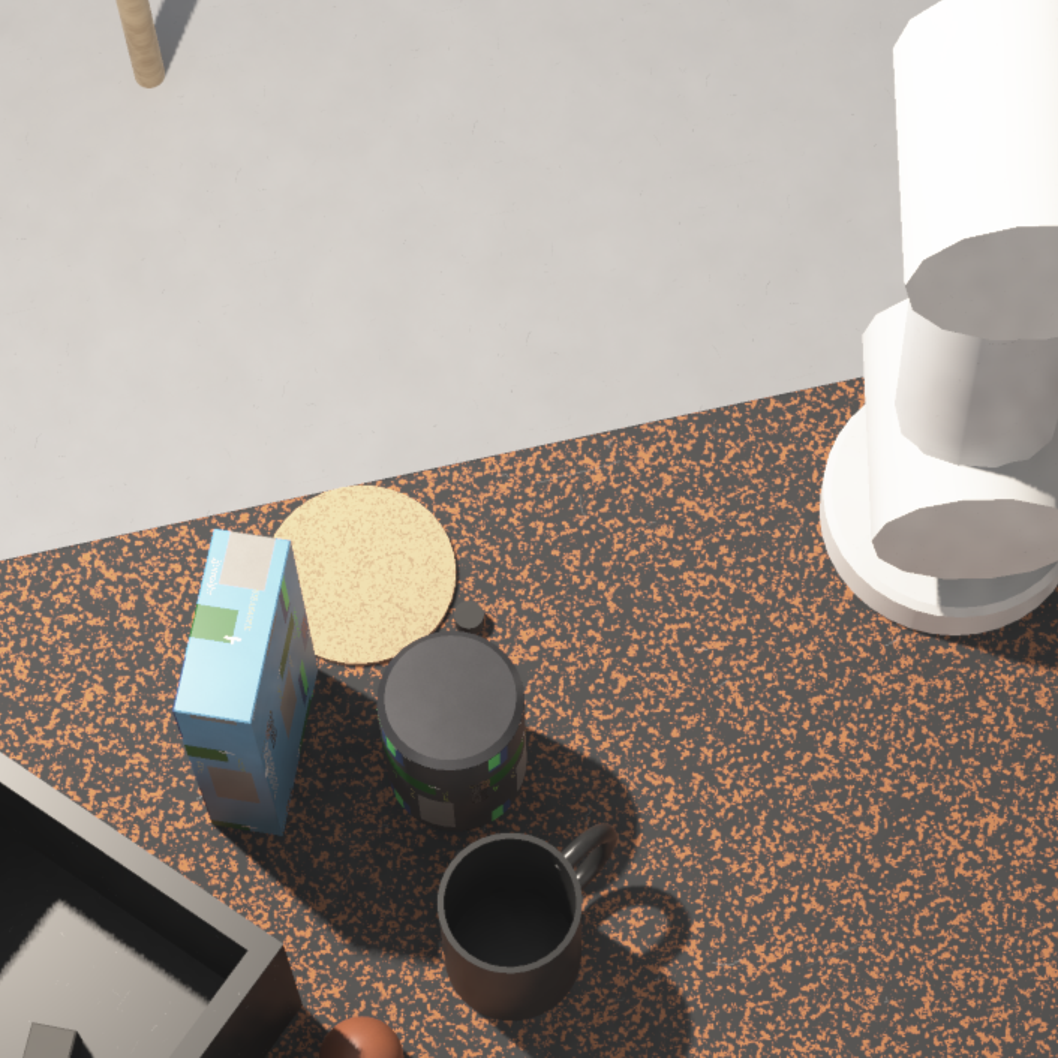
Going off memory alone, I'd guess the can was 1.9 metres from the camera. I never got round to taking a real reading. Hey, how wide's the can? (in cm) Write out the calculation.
Depth ~ 154.9 cm
Endpoints: (382, 739), (525, 723)
Apparent span = sqrt((525 - 382)**2 + (739 - 723)**2) = 144 px
Focal length ~ 3110 px
Actual span = depth * apparent span / focal length = 154.9 * 144 / 3110 = 7.2 cm
